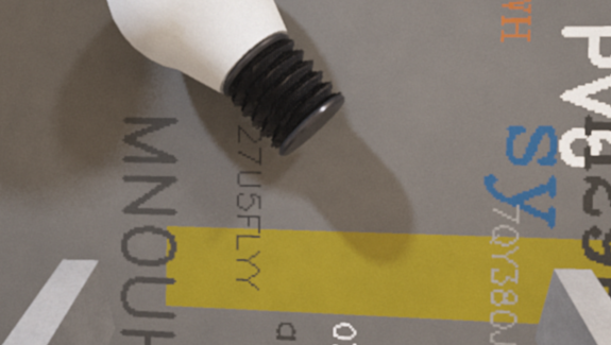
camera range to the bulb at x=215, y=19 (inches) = 5
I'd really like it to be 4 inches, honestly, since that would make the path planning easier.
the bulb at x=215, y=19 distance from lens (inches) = 5
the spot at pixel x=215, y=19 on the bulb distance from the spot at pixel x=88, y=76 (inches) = 3
